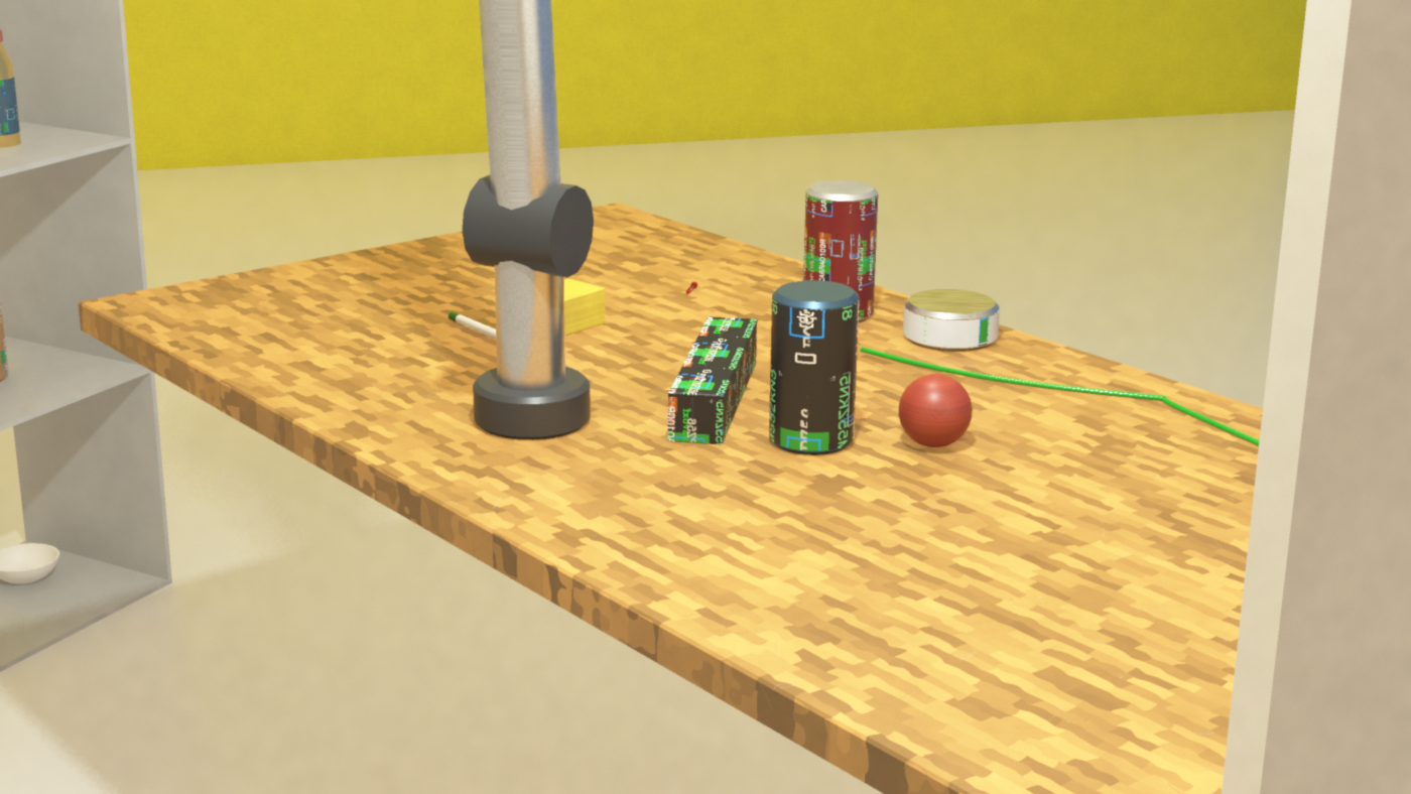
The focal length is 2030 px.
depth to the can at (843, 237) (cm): 183
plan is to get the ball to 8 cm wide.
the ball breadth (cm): 5
